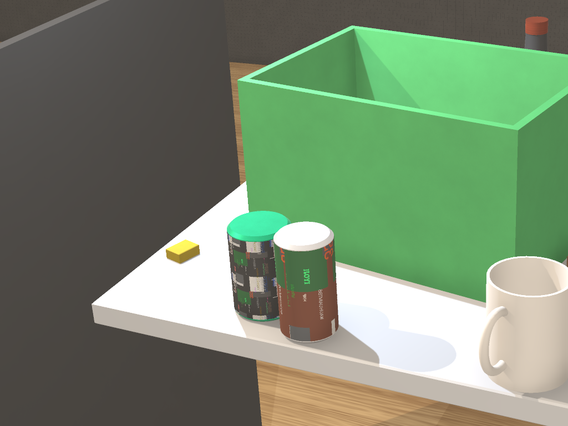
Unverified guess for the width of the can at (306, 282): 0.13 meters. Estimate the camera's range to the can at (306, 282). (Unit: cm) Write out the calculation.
Real size ≈ 6.5 cm
Endpoints: (276, 284), (336, 281)
Size in pixels = sqrt((336 - 276)^2 + (284 - 281)^2) = 60 px
Focal length ≈ 1130 px
Distance = focal length * real size / size in pixels = 1130 * 6.5 / 60 = 122.4 cm
